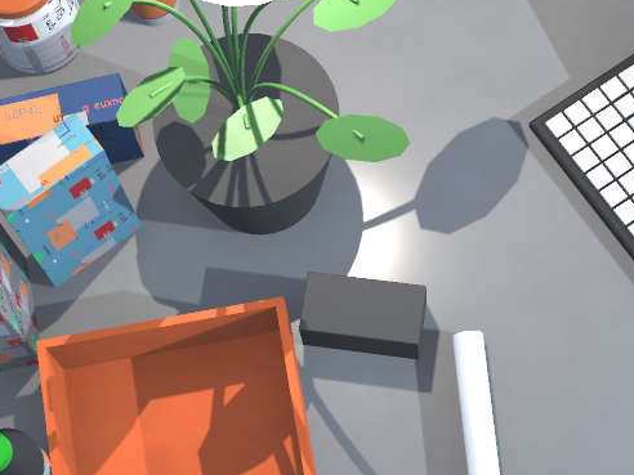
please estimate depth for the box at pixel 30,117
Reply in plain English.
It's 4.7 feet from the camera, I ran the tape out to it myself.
You said it's 4.7 feet.
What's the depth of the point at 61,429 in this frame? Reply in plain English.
The camera is 4.6 feet from the point at 61,429.
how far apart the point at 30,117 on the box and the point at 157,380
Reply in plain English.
Straight line: 0.8 feet.
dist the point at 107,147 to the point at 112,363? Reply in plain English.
0.6 feet
